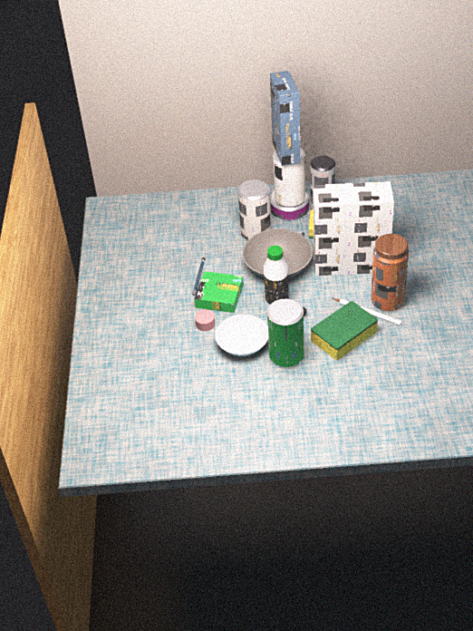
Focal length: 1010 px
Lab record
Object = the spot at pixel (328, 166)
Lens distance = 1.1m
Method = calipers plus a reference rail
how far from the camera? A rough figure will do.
1.1m
